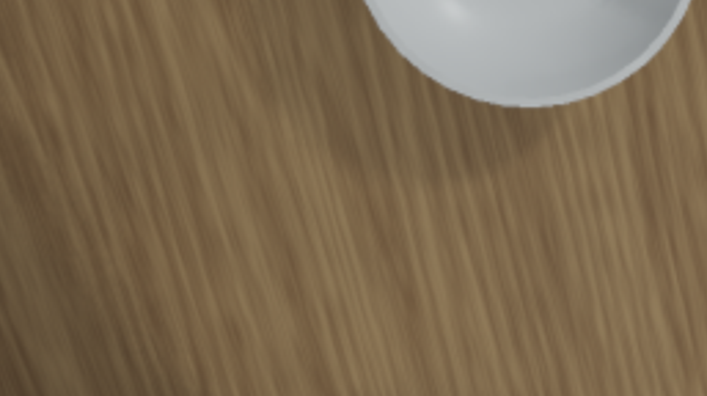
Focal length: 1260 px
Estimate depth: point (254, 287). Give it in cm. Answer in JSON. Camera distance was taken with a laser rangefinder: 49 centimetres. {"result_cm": 49}
